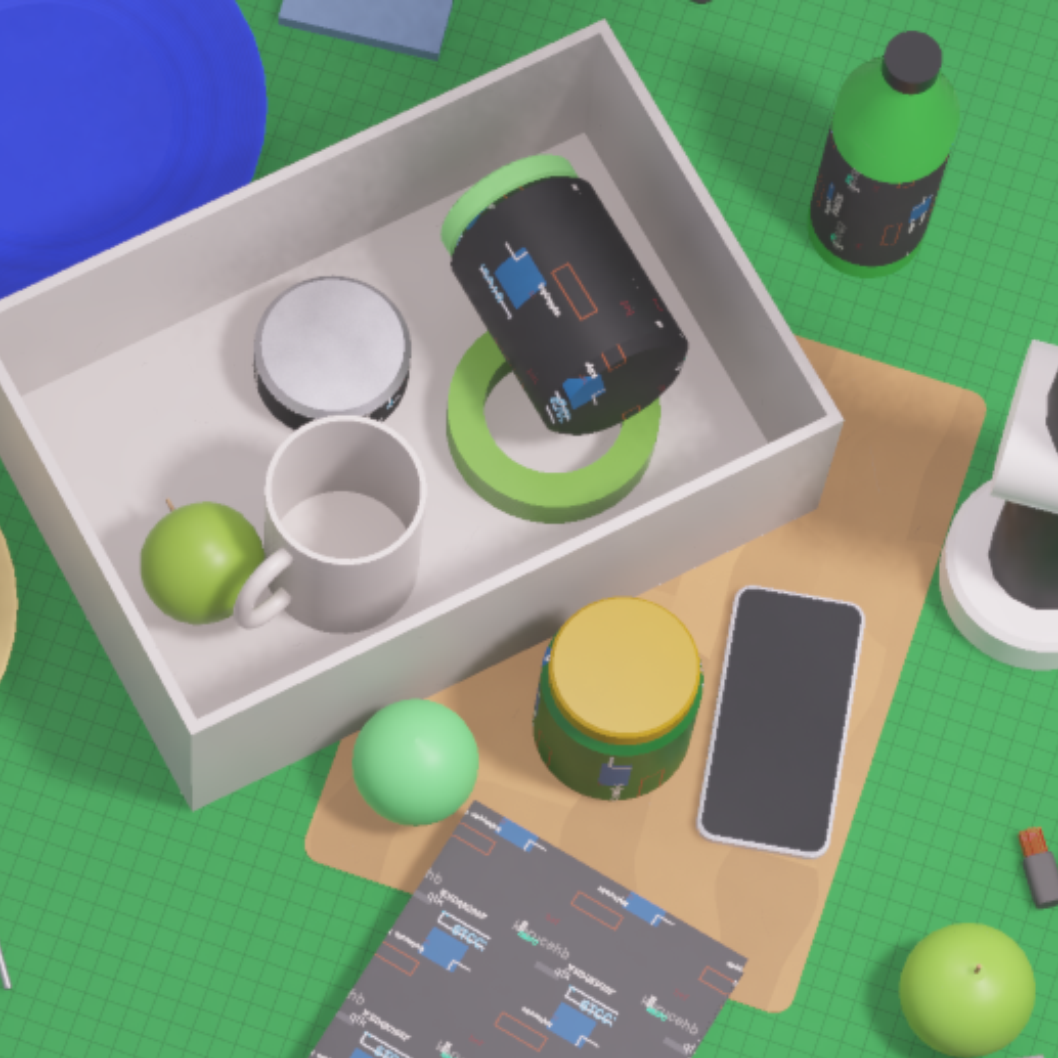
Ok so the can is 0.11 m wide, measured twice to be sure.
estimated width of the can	0.11 m
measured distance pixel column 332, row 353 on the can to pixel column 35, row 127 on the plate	0.29 m
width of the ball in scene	0.09 m
